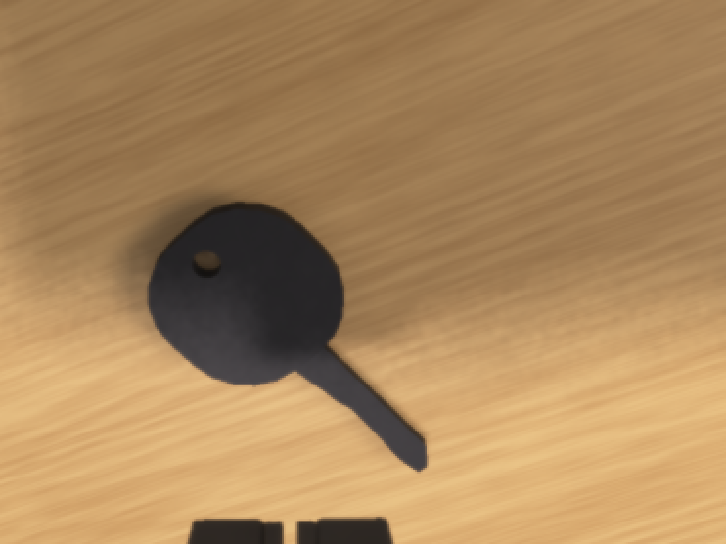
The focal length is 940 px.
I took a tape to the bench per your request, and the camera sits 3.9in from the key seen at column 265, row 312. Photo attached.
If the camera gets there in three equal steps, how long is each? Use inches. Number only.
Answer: 1.3
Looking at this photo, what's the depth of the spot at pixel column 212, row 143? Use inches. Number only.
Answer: 3.7
